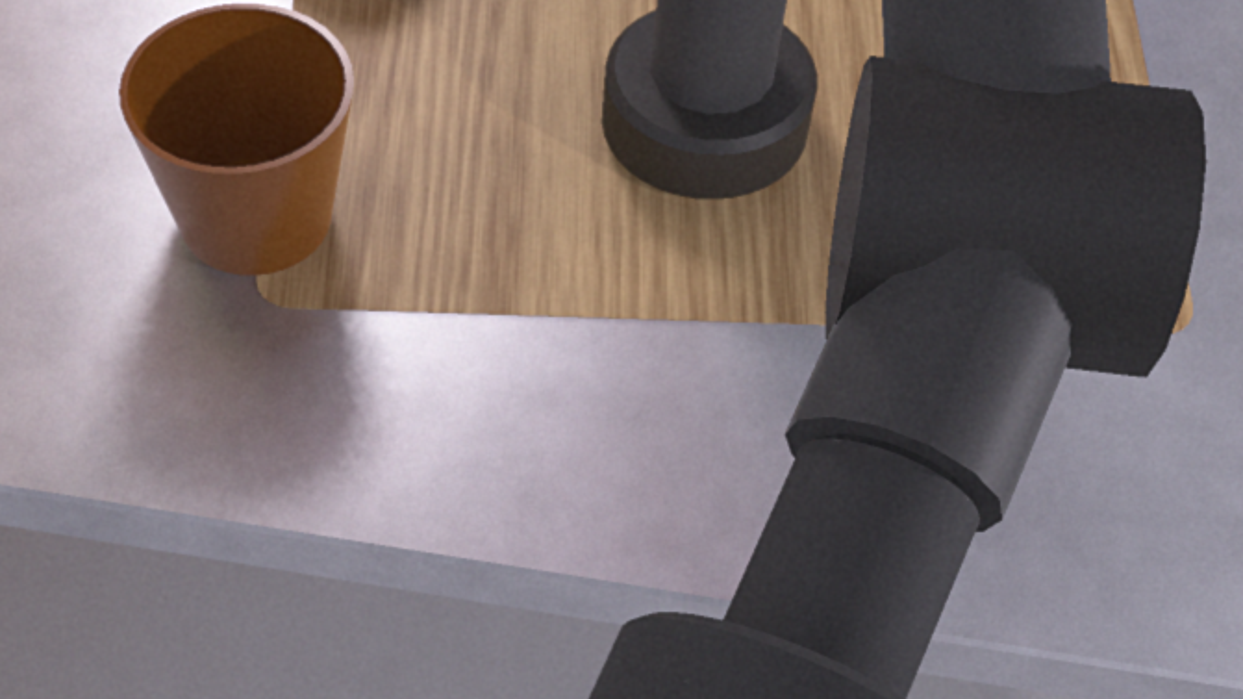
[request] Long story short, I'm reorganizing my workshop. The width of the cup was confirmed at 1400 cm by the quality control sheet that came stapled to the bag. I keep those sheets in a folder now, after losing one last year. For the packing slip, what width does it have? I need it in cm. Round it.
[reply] About 9 cm, going by the photo. Is 1400 cm a typo?
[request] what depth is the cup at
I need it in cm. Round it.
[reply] roughly 81 cm
